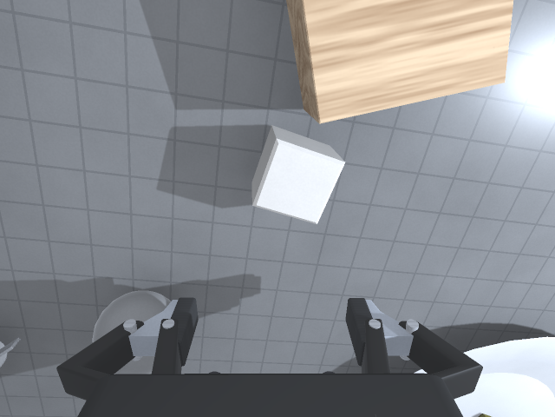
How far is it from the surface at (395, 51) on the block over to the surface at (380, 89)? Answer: 1.2 cm
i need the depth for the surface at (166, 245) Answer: 16 cm
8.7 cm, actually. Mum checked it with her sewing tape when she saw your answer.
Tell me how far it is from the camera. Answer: 8.7 cm
